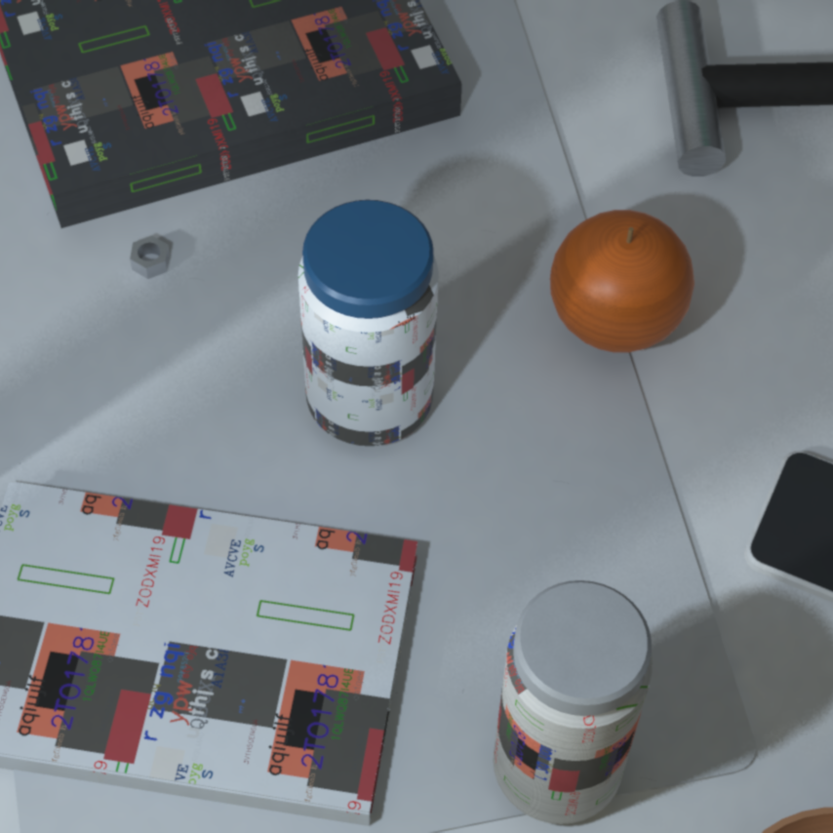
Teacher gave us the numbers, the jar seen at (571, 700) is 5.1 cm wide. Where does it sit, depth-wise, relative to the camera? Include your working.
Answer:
Actual size = 5.1 cm (as stated)
Edge pixels: (503, 685), (638, 719)
Size in pixels = sqrt((638 - 503)**2 + (719 - 685)**2) = 139 px
Focal length ~ 1900 px
Distance = focal length * actual size / size in pixels = 1900 * 5.1 / 139 = 69.7 cm
